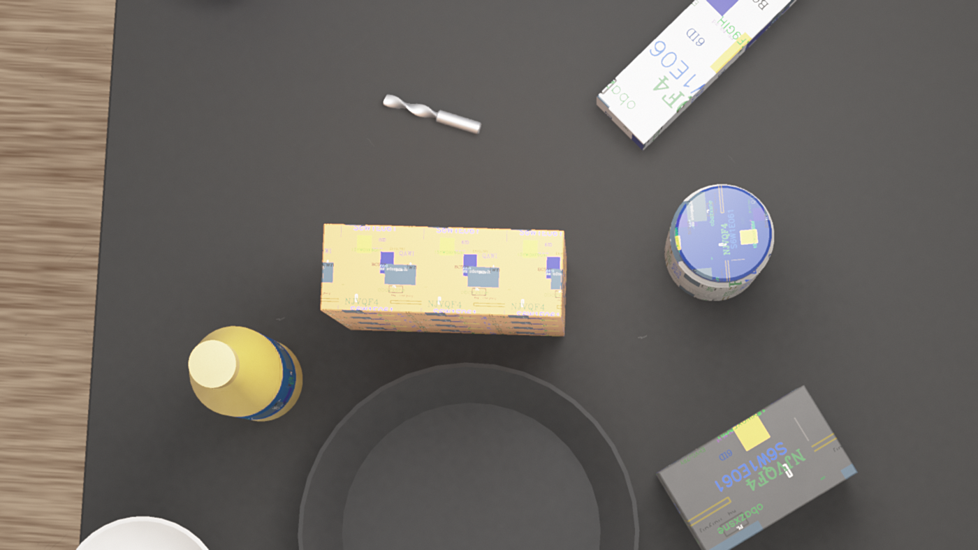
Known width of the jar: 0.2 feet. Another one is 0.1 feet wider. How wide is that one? 0.3 feet
